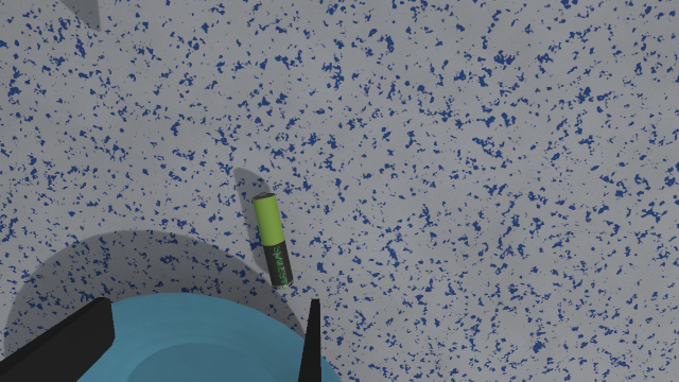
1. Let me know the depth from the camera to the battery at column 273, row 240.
Approximately 164 millimetres
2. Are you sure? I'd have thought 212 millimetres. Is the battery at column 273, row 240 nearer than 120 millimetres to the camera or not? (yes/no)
No
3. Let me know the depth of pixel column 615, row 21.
Approximately 148 millimetres
